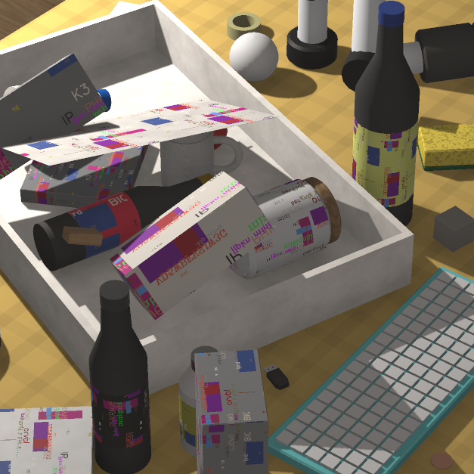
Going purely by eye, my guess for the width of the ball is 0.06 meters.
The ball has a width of 0.07 meters.
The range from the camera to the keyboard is 2.07 meters.
